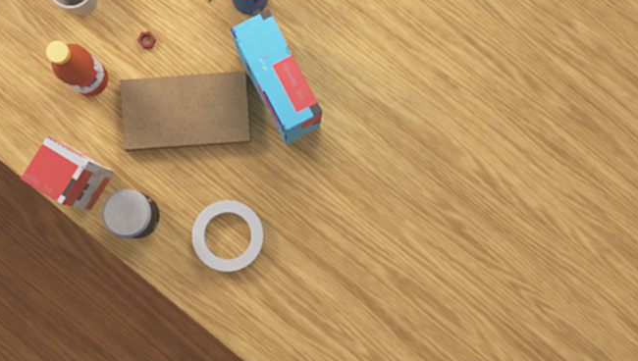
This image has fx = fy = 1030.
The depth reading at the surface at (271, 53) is 1.49 metres.
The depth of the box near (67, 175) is 1.46 metres.
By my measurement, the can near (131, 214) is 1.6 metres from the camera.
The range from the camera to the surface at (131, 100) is 1.69 metres.
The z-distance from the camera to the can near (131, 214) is 1.6 metres.
